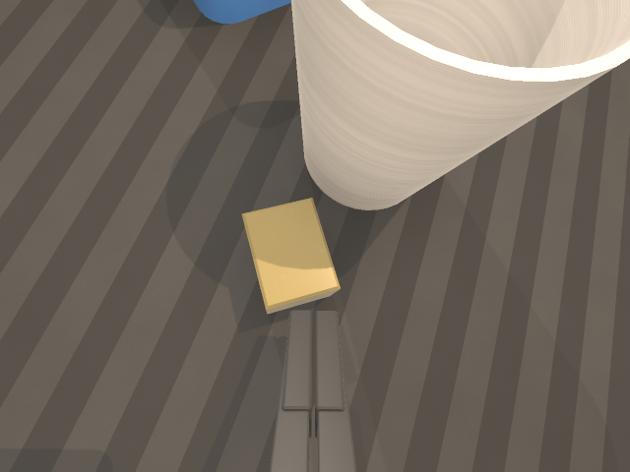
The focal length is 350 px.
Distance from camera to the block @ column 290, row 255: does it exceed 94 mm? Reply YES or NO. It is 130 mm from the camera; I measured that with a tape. YES.
